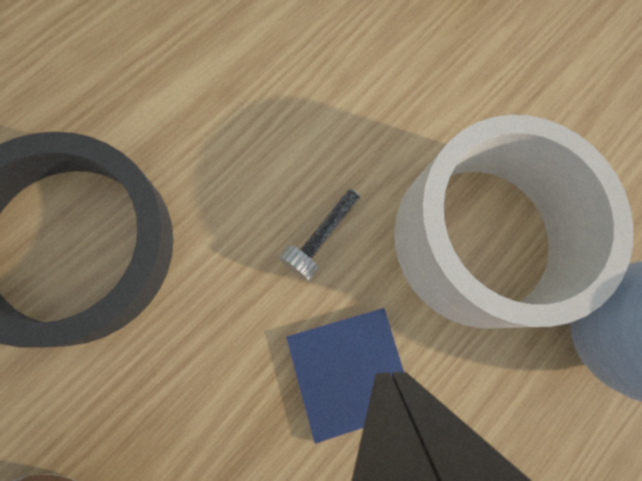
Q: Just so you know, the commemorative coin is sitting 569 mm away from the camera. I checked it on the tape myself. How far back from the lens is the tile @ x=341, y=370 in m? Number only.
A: 0.211
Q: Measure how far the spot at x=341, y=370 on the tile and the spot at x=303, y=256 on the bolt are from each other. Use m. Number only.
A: 0.058
